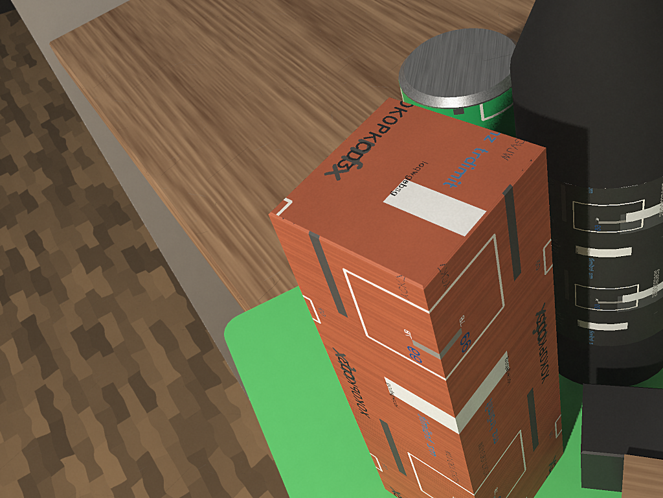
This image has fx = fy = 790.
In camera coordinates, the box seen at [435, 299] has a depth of 24 cm.
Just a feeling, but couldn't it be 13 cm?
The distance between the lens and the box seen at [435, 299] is 24 cm.
